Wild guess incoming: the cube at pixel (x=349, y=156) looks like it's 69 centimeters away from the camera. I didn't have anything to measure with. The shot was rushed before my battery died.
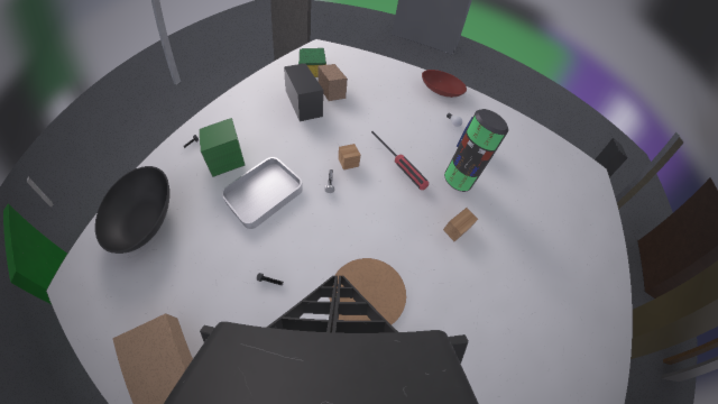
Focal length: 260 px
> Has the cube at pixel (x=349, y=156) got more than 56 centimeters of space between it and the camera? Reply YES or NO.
NO.
